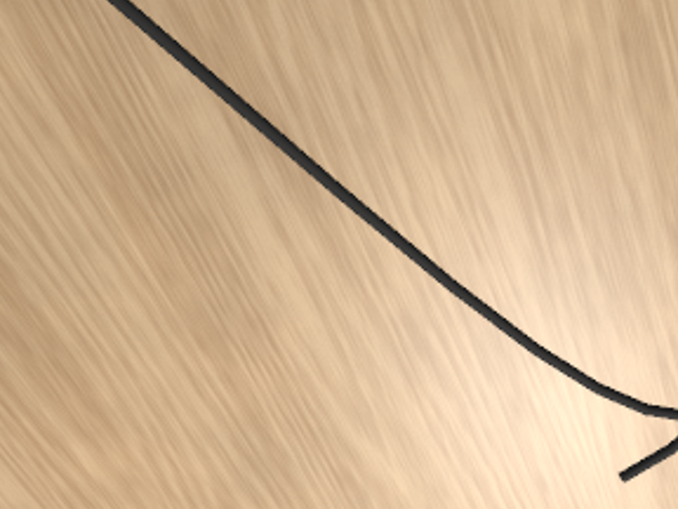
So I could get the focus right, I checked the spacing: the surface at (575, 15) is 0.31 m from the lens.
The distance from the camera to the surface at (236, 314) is 0.38 m.
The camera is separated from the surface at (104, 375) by 0.401 m.
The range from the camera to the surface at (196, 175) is 0.351 m.
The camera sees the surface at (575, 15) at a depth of 0.31 m.
